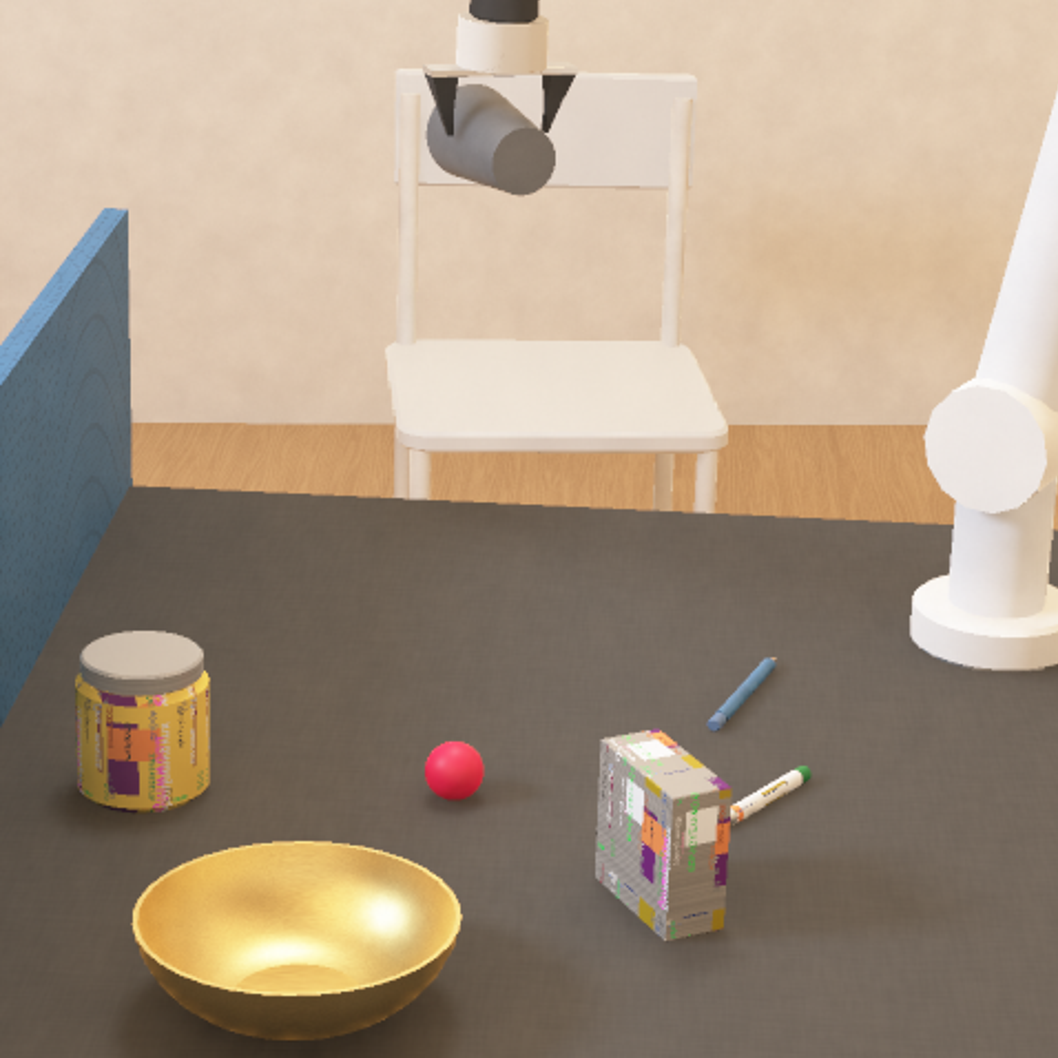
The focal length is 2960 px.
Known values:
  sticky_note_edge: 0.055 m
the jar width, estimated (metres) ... 0.09
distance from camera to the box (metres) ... 1.82
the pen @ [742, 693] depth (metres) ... 2.19
